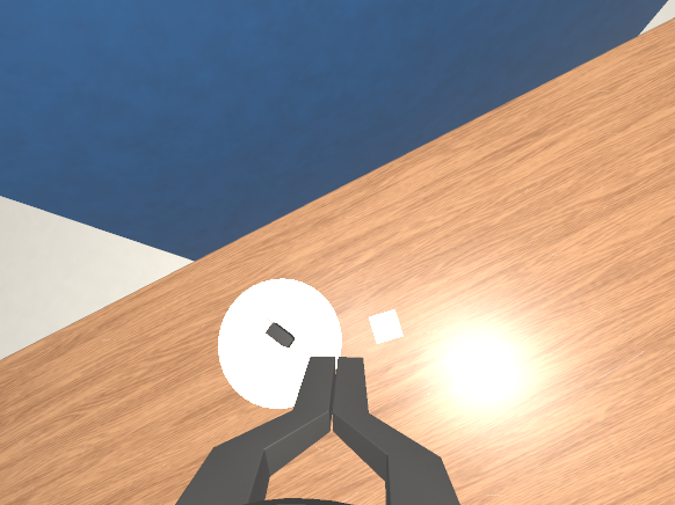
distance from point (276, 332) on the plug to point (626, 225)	44 cm
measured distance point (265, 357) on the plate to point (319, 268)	12.9 cm
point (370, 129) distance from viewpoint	110.4 cm
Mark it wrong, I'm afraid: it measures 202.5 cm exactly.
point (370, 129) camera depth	202.5 cm
